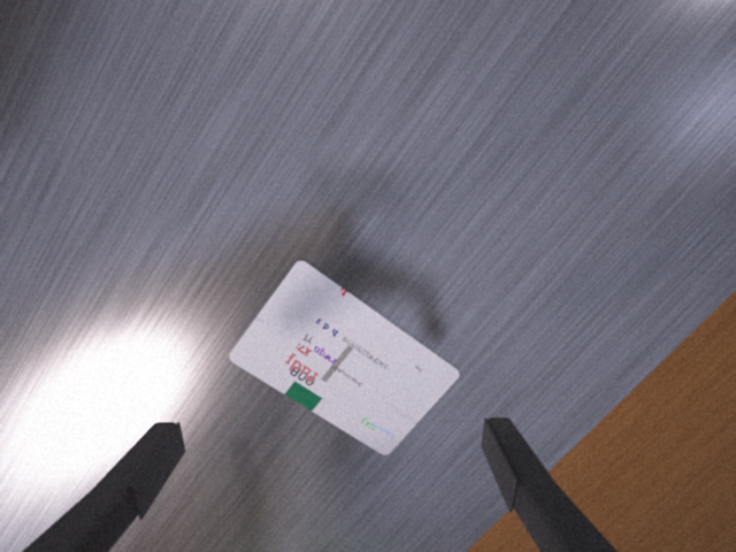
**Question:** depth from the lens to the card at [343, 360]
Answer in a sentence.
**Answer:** The camera depth at the card at [343, 360] is 5.6 inches.

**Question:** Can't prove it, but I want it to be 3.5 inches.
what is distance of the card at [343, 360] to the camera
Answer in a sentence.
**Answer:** The camera is separated from the card at [343, 360] by 5.6 inches.

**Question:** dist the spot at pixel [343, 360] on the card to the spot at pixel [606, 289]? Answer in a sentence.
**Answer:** Measured point to point, the spot at pixel [343, 360] on the card and the spot at pixel [606, 289] are 4.5 inches apart.

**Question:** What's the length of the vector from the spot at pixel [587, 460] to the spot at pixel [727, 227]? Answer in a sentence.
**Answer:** Measured in 3D, the distance from the spot at pixel [587, 460] to the spot at pixel [727, 227] is 53.5 inches.

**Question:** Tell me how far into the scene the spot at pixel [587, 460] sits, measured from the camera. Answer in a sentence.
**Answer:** The spot at pixel [587, 460] is at a depth of 45.3 inches.

